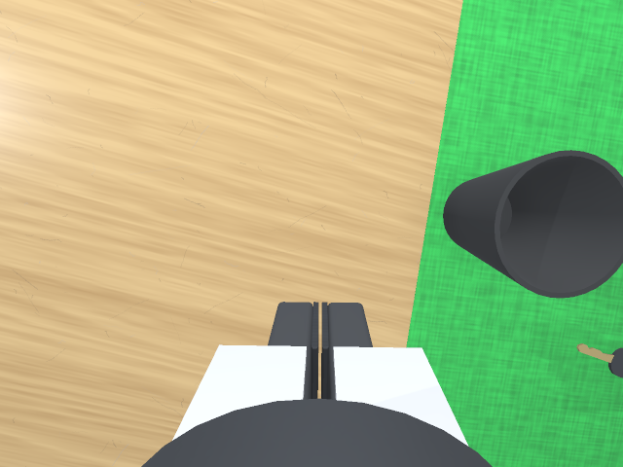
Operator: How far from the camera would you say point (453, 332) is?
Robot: Roughly 33.4 cm from the viewpoint.
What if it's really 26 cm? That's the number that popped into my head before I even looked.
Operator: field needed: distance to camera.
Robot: Roughly 33.4 cm.
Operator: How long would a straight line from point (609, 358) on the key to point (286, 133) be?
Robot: Straight line: 31.8 cm.
